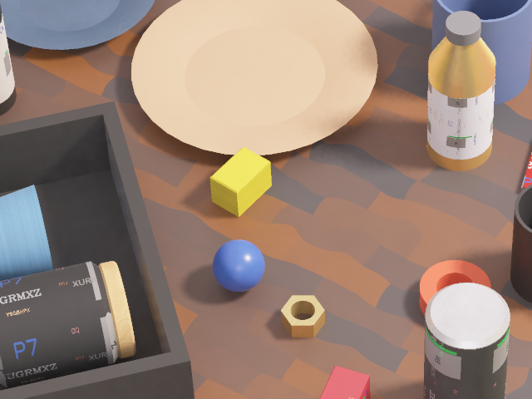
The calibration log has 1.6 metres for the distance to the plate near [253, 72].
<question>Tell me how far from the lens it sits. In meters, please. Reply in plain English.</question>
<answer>1.6 metres, going by the figure you gave.</answer>
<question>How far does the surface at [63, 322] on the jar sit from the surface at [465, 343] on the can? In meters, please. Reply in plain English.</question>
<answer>I get 0.25 metres.</answer>
